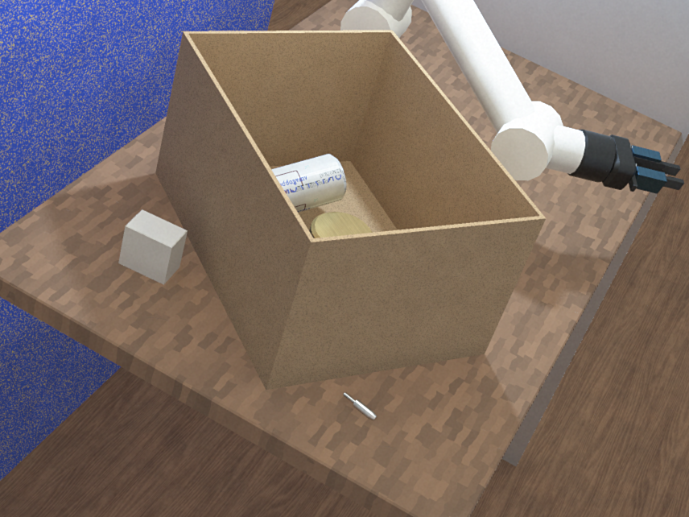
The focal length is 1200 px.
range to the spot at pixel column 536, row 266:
5 ft
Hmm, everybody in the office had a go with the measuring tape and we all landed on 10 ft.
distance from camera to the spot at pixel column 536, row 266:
10 ft
